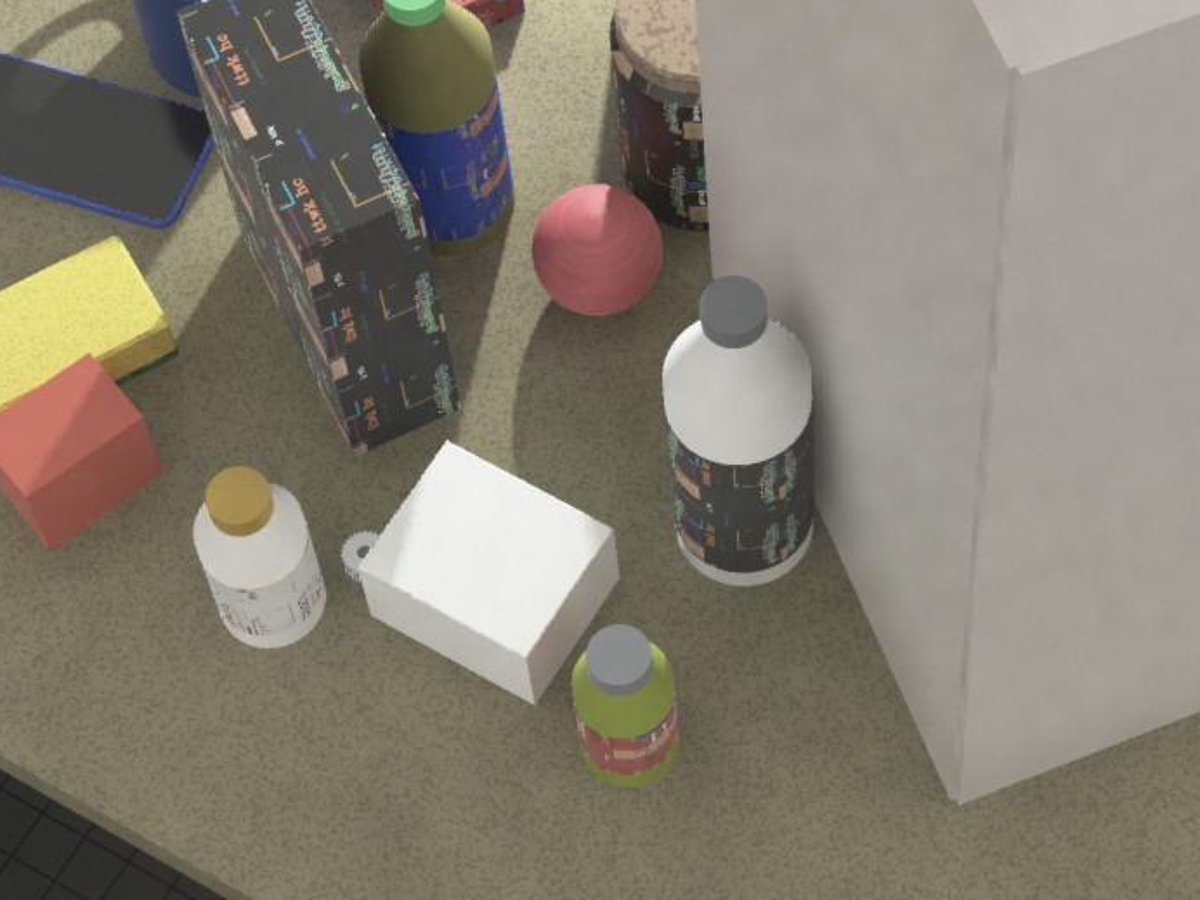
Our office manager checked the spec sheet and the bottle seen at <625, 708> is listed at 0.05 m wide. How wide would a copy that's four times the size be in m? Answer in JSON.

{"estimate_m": 0.2}

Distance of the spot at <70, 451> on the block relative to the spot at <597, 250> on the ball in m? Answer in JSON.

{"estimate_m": 0.3}

